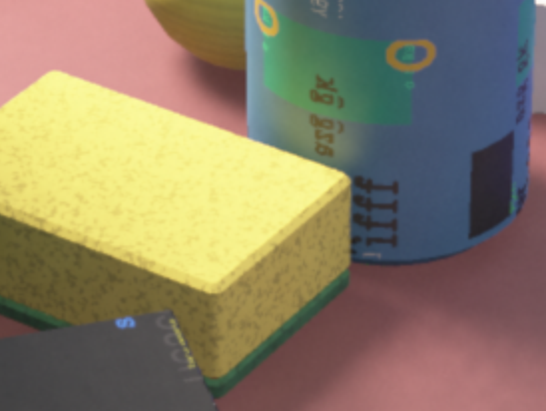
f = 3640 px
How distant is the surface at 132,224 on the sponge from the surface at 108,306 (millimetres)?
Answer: 23
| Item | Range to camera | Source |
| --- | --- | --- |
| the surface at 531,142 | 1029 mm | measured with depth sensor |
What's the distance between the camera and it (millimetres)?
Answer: 1029
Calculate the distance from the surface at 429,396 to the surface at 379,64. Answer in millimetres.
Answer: 86
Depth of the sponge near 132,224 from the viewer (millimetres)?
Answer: 931
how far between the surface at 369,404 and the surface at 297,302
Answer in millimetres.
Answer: 37
